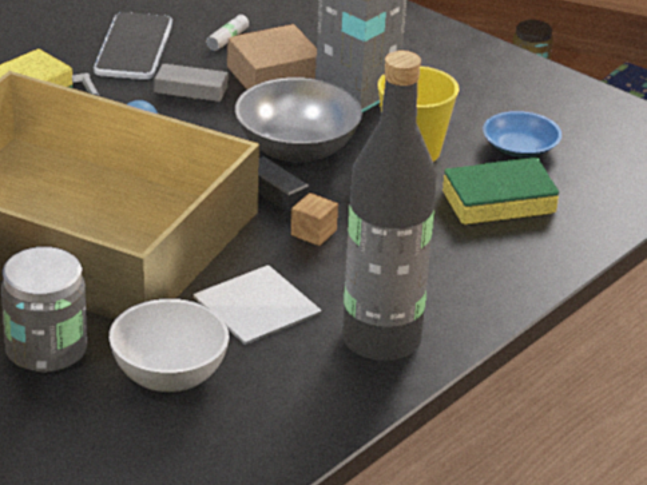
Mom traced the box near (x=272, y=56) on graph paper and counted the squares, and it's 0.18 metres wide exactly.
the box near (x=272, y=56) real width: 0.18 metres
